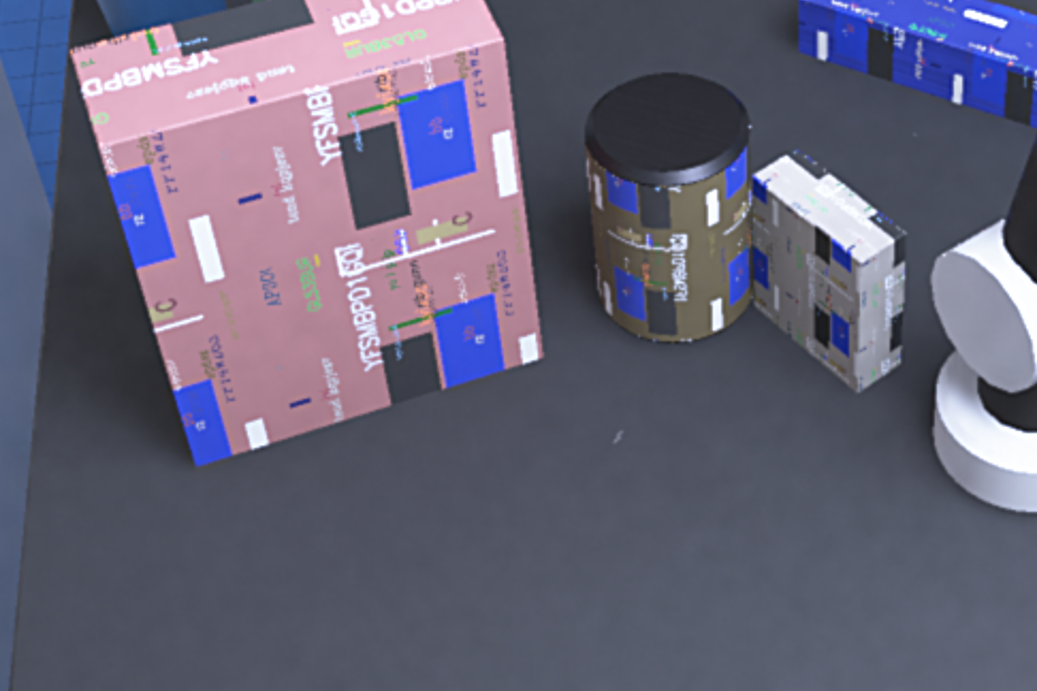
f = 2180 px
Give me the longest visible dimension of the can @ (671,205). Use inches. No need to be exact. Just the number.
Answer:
5
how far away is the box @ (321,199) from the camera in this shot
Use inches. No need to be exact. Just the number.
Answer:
35
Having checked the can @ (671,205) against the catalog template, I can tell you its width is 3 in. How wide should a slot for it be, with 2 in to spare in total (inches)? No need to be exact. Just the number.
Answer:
5
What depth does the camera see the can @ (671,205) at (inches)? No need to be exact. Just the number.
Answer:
40
